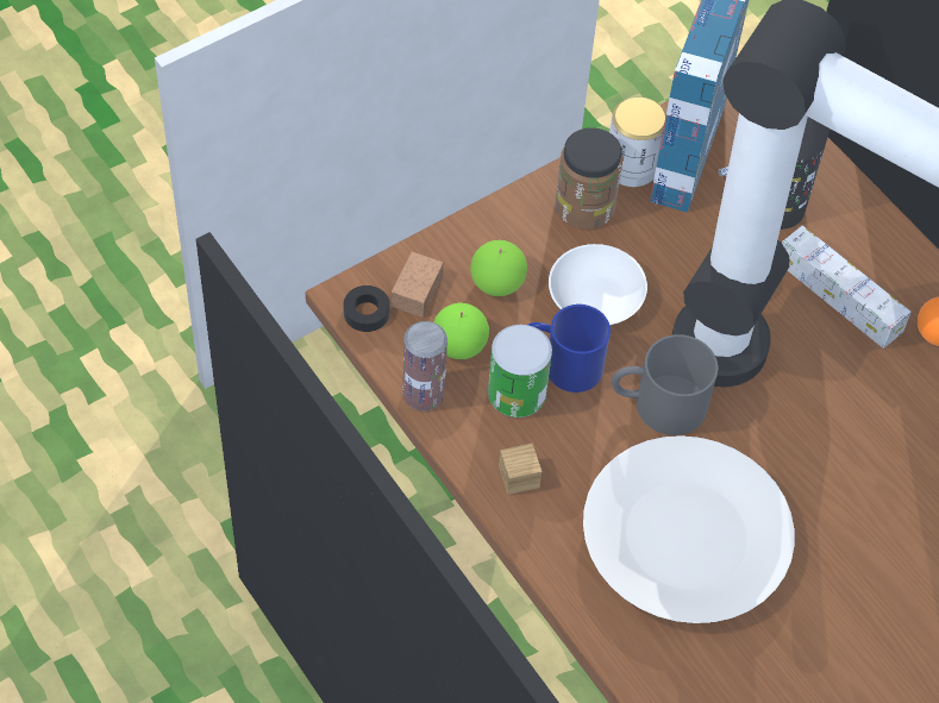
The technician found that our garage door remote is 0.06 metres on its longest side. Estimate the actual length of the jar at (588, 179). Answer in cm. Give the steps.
Depth ~ 265.2 cm
Edge pixels: (583, 227), (595, 129)
Size in pixels = sqrt((595 - 583)**2 + (227 - 129)**2) = 99 px
Focal length ~ 2000 px
Physical size = depth * size in pixels / focal length = 265.2 * 99 / 2000 = 13.1 cm
